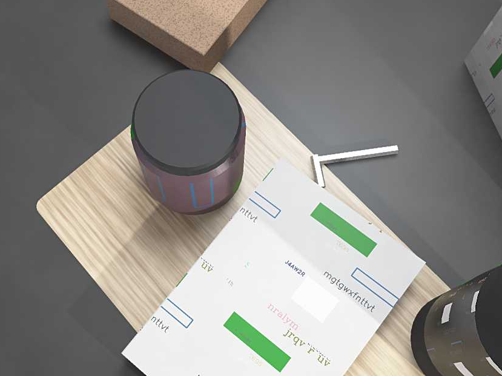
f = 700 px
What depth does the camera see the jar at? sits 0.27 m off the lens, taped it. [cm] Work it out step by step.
Distance from the camera = 27.0 cm (as stated)
No estimate is needed, so the answer is 27.0 cm.
